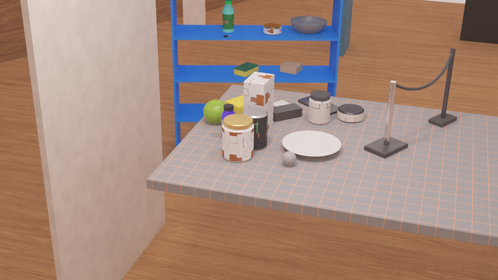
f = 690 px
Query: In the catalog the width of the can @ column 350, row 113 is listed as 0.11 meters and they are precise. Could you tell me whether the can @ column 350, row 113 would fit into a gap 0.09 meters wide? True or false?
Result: False
